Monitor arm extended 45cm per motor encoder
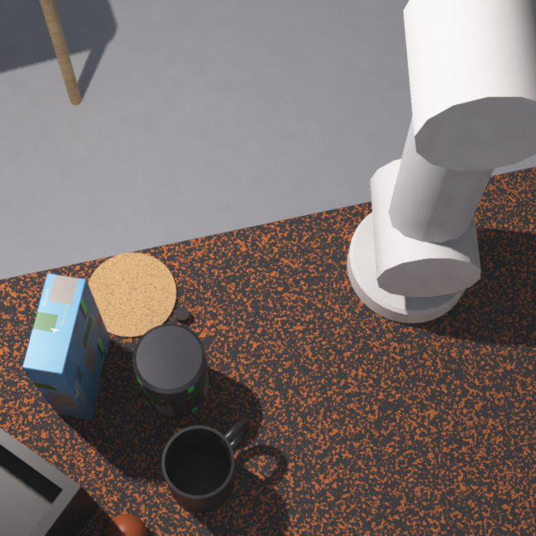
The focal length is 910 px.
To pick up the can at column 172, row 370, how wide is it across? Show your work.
Depth ~ 91.0 cm
Edges: (139, 381), (206, 359)
Apparent size = sqrt((206 - 139)**2 + (381 - 359)**2) = 71 px
Actual size = depth * apparent size / focal length = 91.0 * 71 / 910 = 7.1 cm
